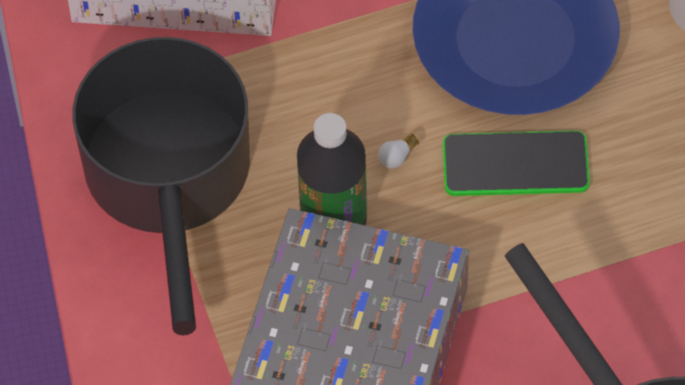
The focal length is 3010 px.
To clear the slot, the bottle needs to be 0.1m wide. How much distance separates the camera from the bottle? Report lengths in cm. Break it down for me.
Physical size ≈ 6.3 cm
Opposite edges: (298, 170), (365, 169)
Size in pixels = sqrt((365 - 298)^2 + (170 - 169)^2) = 67 px
Depth = focal length * physical size / size in pixels = 3010 * 6.3 / 67 = 283.0 cm
